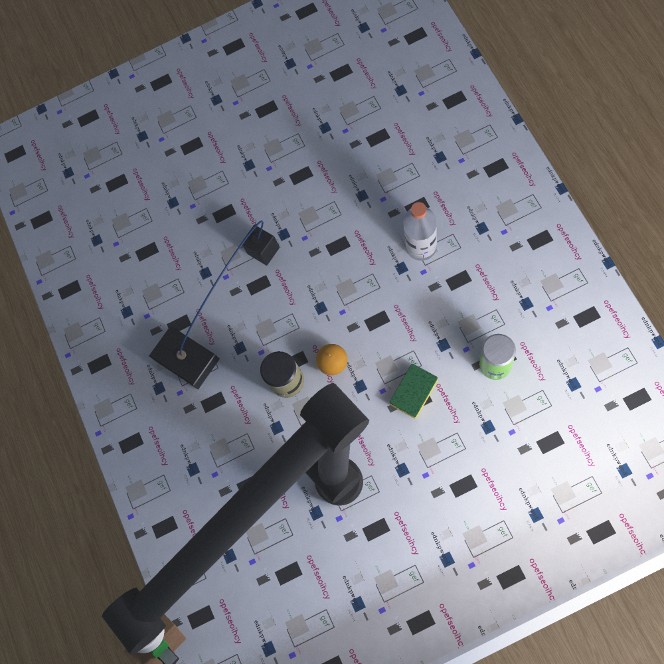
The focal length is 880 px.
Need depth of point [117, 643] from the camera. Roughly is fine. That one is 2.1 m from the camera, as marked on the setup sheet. 2.1 m.
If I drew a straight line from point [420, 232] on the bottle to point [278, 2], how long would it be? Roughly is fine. ~0.6 m.
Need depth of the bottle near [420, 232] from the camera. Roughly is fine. ~1.5 m.
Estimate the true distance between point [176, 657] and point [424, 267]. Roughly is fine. ~0.8 m.
